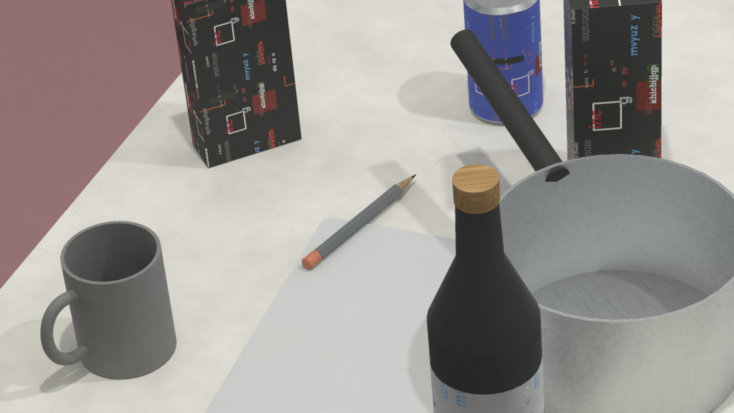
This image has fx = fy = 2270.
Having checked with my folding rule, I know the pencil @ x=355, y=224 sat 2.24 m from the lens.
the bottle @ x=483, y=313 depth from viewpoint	1.75 m.
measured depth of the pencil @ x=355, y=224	2.24 m.
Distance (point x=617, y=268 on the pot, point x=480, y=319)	0.44 m.
